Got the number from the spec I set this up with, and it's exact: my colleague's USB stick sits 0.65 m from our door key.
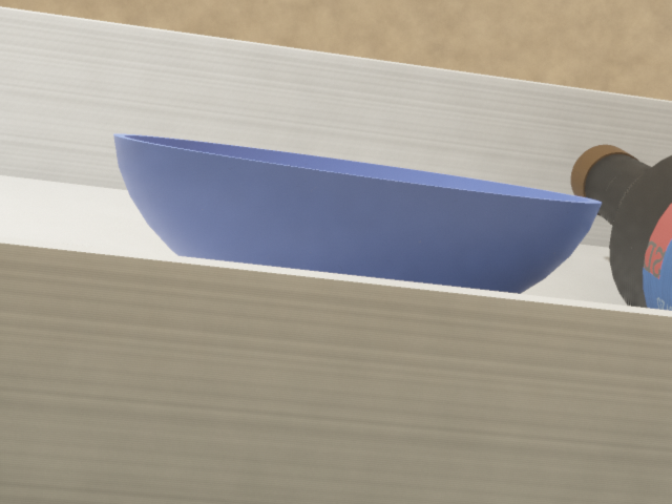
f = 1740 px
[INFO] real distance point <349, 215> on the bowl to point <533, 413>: 0.067 m.
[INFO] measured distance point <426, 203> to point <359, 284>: 0.047 m.
